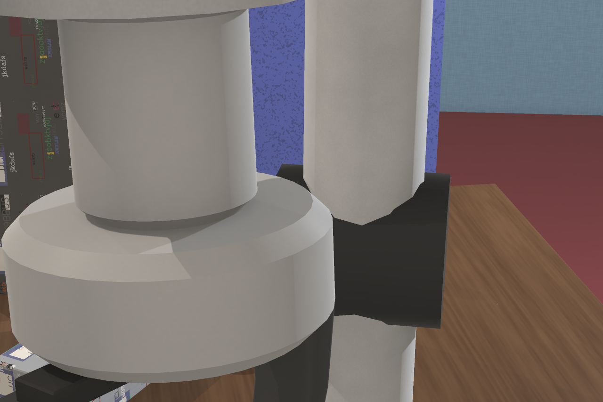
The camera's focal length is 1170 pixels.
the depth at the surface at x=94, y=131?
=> 25.1cm.
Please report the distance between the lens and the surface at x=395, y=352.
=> 72.9cm.
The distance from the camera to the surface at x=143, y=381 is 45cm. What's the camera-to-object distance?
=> 45cm.
